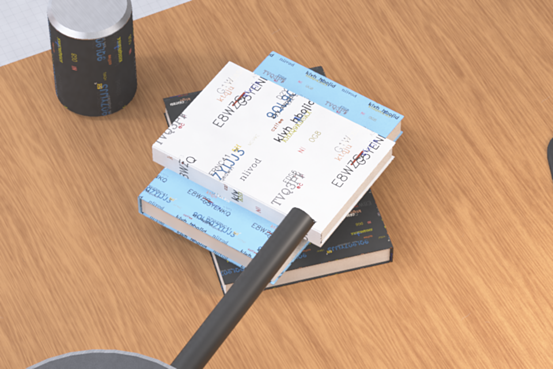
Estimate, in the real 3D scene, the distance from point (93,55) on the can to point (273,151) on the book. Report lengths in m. Around 0.18 m.
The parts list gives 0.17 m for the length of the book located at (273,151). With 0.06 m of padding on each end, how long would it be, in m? That would be 0.29 m.
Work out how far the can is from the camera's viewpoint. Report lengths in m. 2.02 m from the camera.
